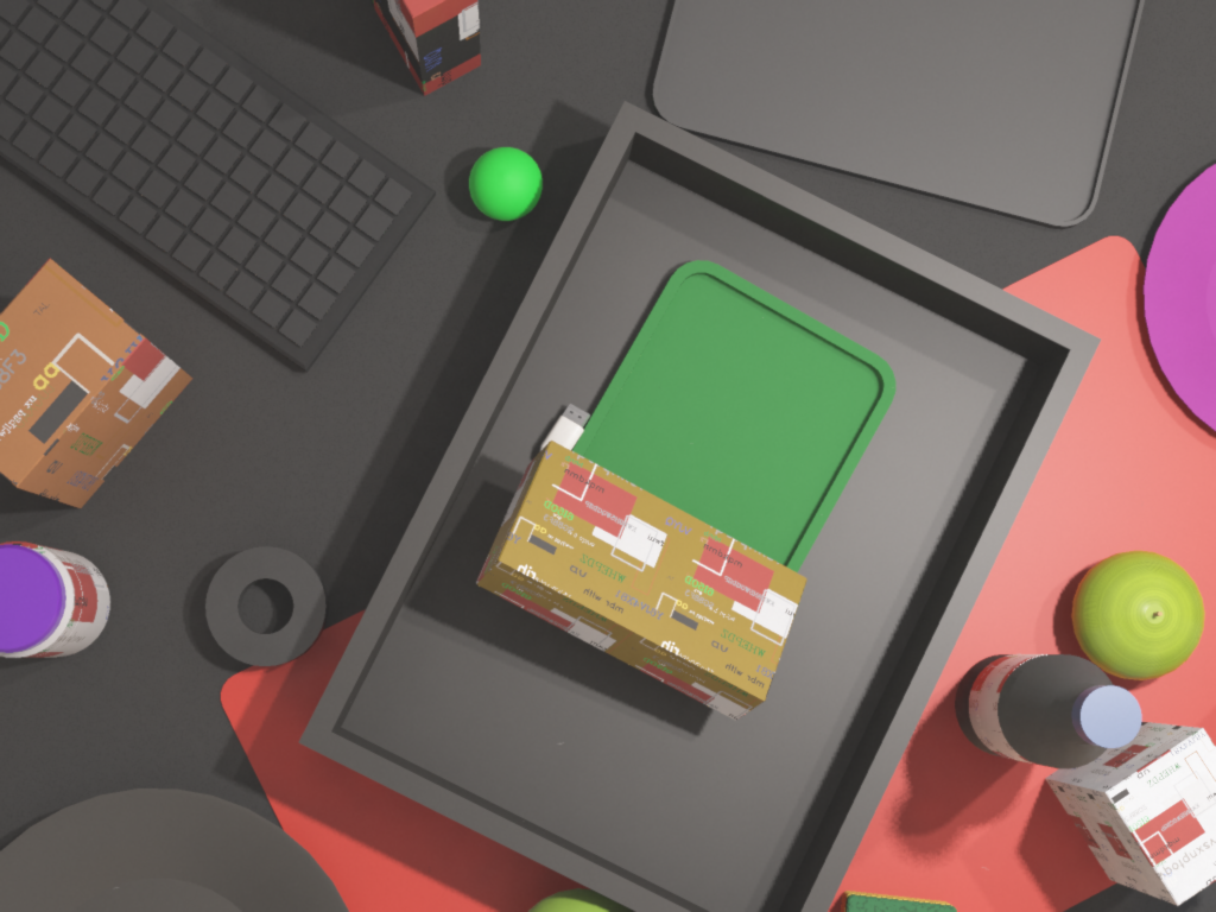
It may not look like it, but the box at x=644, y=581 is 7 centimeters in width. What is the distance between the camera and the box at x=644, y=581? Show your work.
Real size ≈ 7.0 cm (as stated)
Edge pixels: (609, 654), (683, 512)
Size in the image = √((683 − 609)² + (654 − 512)²) = 160 px
Focal length ≈ 2230 px
Depth = focal length × real size ÷ size in the image = 2230 × 7.0 ÷ 160 = 97.6 cm
